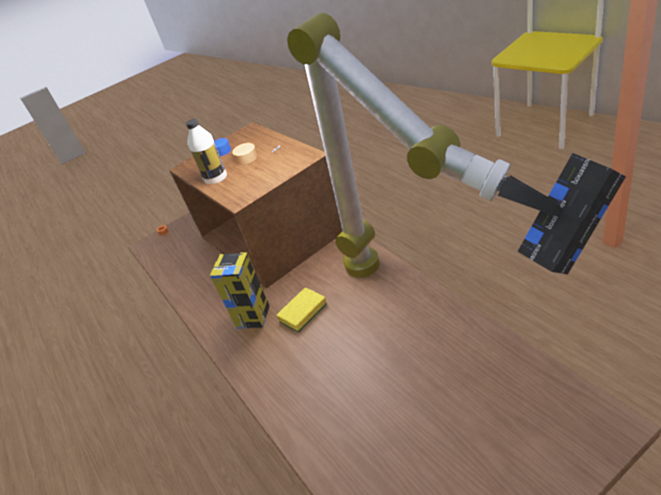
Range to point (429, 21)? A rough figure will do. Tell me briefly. In camera coordinates, point (429, 21) has a depth of 355 centimeters.
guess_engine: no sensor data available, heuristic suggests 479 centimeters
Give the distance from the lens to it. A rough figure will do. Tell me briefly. The scene depth at point (429, 21) is 355 centimeters.
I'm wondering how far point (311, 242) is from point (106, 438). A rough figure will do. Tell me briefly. From point (106, 438) to point (311, 242) it is 134 centimeters.
